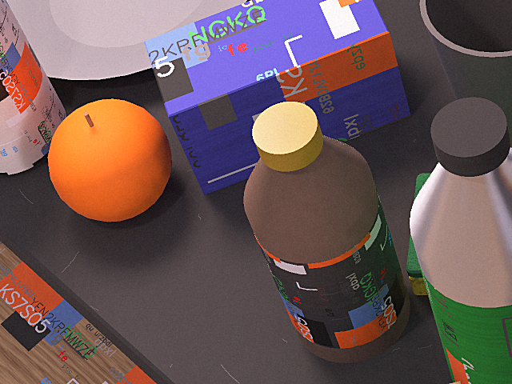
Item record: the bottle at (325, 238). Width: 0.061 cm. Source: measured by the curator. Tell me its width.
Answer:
It looks closer to 0.061 m, so I'd double-check that 0.061 cm.
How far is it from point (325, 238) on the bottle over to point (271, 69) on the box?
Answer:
0.15 m
